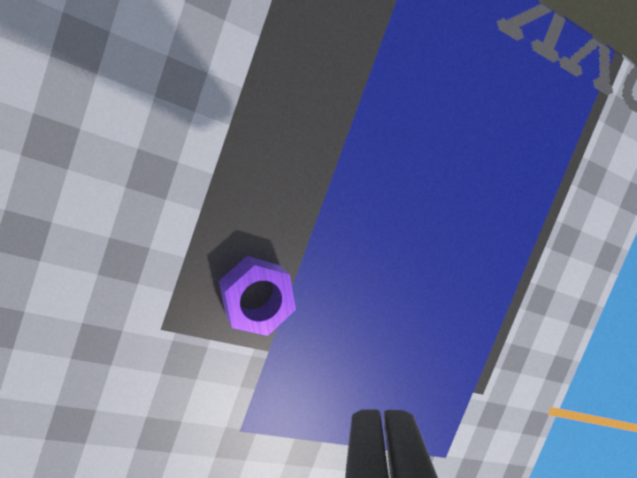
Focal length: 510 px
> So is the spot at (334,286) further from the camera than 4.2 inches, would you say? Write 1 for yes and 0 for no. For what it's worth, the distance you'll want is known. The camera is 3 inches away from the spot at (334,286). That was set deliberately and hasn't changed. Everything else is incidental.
0.
